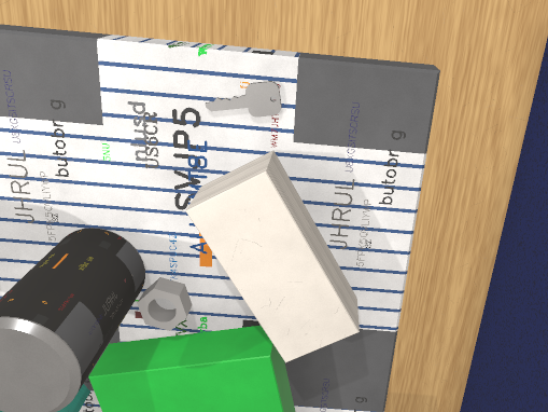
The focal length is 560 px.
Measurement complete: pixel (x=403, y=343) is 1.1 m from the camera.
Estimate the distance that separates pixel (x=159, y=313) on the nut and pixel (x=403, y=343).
0.794 m.
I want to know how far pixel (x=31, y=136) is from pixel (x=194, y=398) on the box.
0.207 m.
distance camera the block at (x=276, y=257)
0.345 m.
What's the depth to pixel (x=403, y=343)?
1.1 m.
